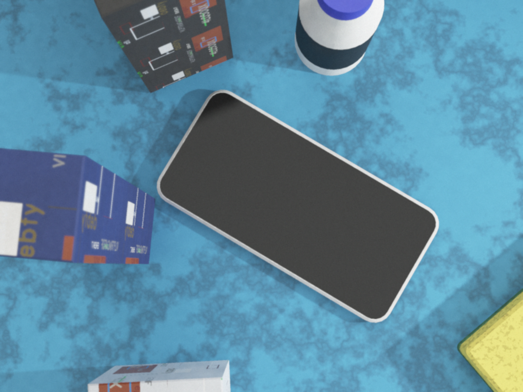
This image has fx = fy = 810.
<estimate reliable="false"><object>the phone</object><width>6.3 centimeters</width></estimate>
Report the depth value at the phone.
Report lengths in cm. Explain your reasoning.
Real span: about 7.6 cm
Opposite edges: (265, 260), (331, 150)
Apparent span = sqrt((331 - 265)^2 + (260 - 150)^2) = 128 px
Distance from the camera = focal length * real span / apparent span = 810 * 7.6 / 128 = 48.1 cm
